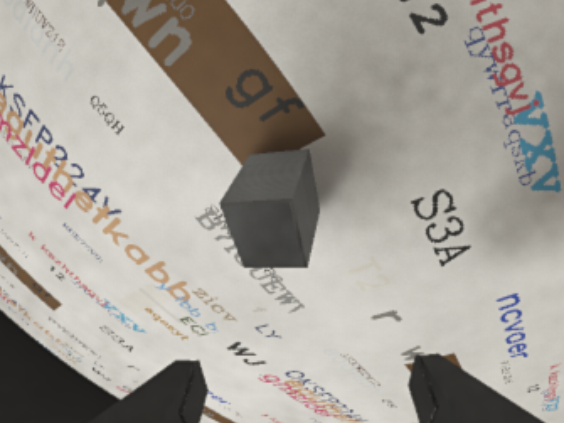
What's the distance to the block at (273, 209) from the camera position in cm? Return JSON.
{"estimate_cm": 8.6}
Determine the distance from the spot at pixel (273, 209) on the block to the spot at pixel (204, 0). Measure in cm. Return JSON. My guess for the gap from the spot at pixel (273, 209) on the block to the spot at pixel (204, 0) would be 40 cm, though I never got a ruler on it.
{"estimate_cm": 6.6}
